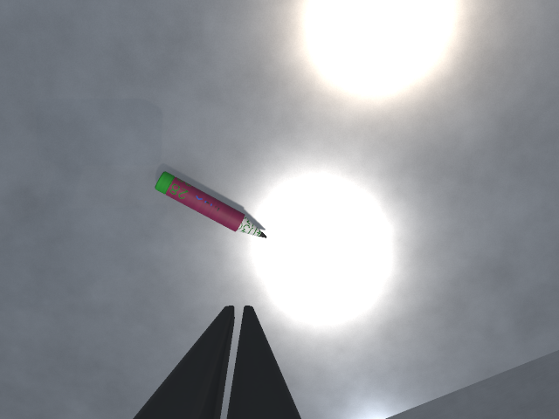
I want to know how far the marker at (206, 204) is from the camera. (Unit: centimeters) 35.7 cm
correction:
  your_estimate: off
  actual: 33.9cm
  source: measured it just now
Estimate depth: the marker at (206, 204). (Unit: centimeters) 33.9 cm
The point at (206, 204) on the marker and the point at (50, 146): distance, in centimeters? 12.9 cm
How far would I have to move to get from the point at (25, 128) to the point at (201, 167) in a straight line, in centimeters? 13.6 cm
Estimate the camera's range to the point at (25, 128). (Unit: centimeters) 33.4 cm
